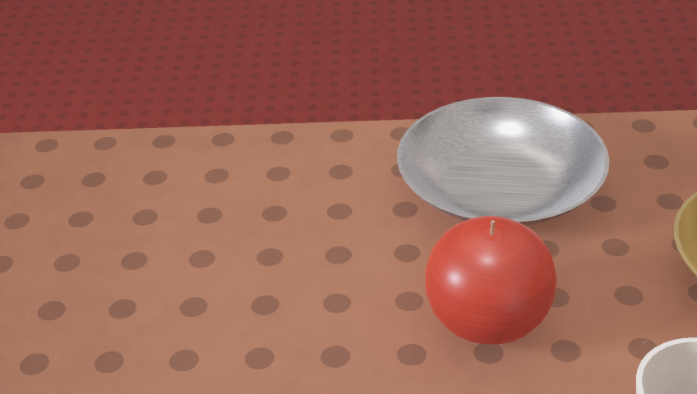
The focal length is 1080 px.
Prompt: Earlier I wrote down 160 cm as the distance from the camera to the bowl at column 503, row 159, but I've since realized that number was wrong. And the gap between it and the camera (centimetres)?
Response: 85.2

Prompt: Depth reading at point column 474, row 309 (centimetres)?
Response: 65.9

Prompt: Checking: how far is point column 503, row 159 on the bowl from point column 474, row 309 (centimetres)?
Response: 22.1

